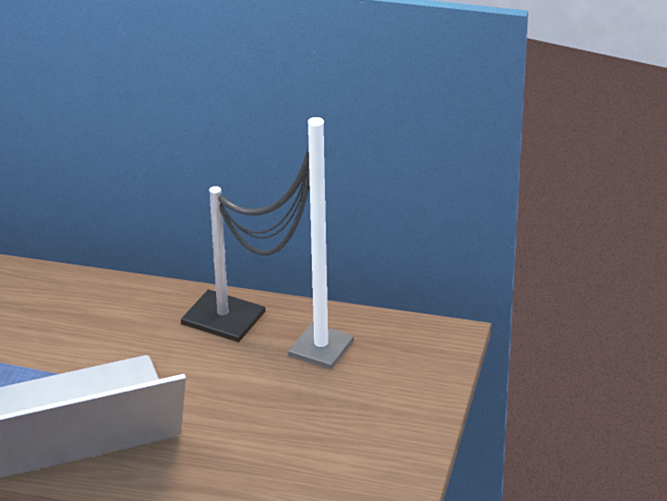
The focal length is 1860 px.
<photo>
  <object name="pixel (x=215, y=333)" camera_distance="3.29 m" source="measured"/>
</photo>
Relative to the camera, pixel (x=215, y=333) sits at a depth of 3.29 m.
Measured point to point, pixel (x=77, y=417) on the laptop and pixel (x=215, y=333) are 0.44 m apart.
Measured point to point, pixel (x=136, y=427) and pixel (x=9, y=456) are 0.21 m apart.
